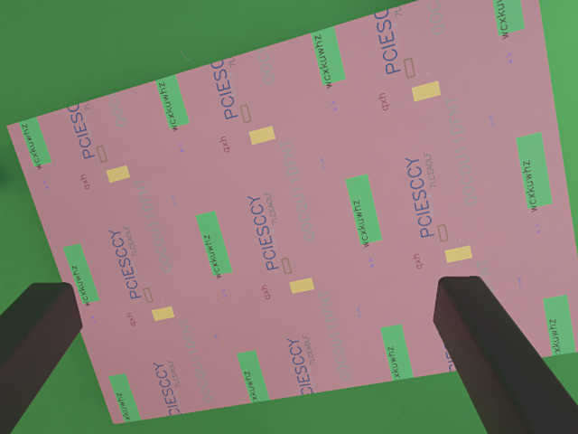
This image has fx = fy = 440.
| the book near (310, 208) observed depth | 189 millimetres |
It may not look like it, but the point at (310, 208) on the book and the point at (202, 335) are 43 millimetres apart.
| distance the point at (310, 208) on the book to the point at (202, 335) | 43 millimetres |
